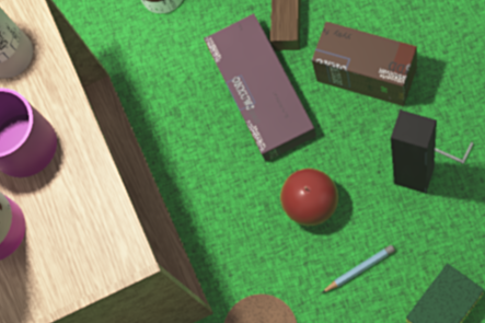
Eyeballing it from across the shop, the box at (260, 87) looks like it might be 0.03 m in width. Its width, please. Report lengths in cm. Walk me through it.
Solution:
Distance ≈ 140.0 cm
Edge pixels: (235, 100), (284, 74)
Span in the image = √((284 − 235)² + (100 − 74)²) = 55 px
Focal length ≈ 1010 px
Actual span = distance × span in the image / focal length = 140.0 × 55 / 1010 = 7.6 cm
